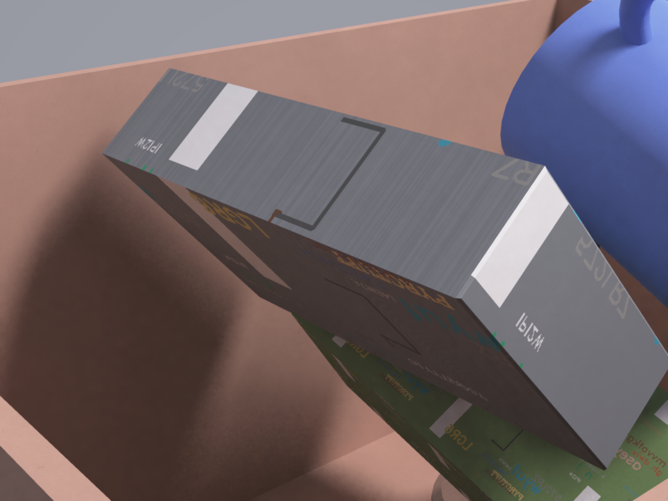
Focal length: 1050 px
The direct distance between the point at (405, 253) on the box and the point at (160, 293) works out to 19.8 centimetres.
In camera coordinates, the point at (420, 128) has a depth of 50.8 centimetres.
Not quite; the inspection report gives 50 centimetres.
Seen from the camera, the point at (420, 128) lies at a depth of 50 centimetres.
